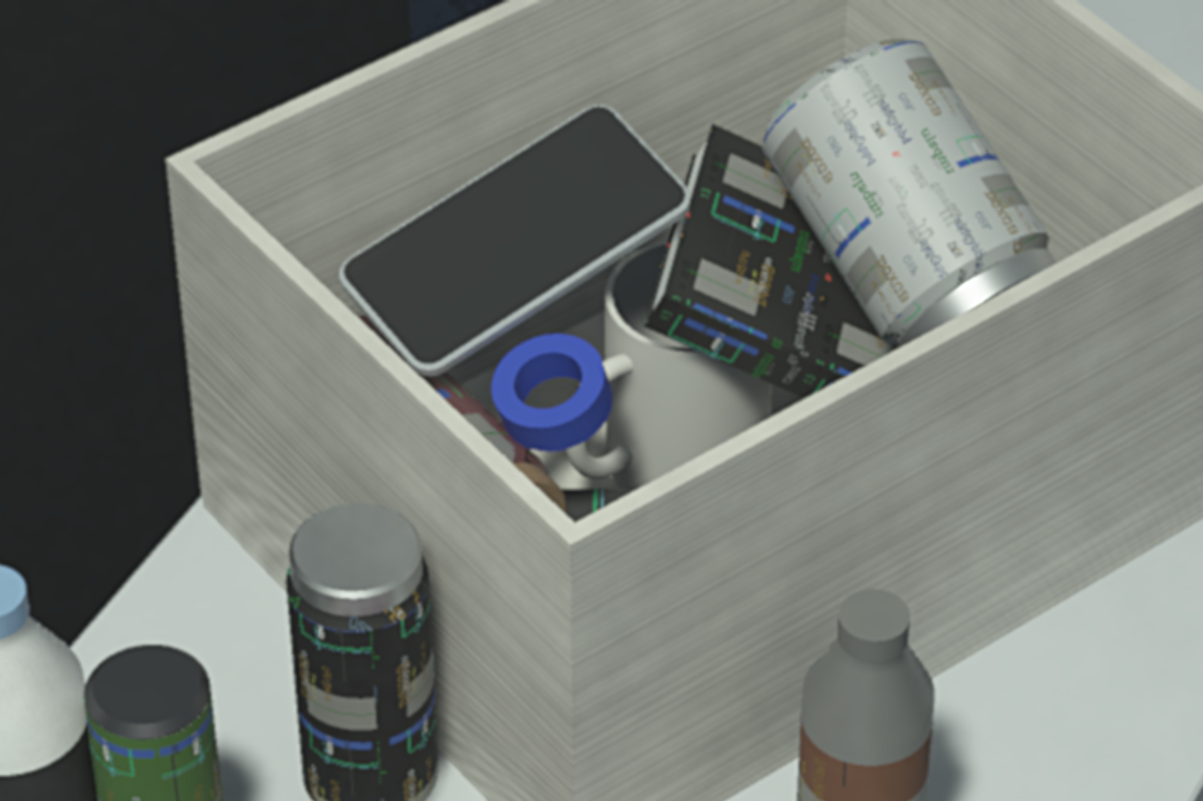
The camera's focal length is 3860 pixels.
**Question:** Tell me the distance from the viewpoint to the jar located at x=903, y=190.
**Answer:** 1.74 m.

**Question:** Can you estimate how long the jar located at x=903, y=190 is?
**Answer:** Around 0.13 m long.

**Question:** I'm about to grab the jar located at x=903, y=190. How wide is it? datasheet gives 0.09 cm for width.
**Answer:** I think there's been a mix-up: it looks like 0.09 m, not 0.09 cm.

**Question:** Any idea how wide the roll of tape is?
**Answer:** I'd estimate 0.05 m.

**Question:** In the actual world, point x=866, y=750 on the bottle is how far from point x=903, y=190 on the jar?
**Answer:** It's about 0.27 m.

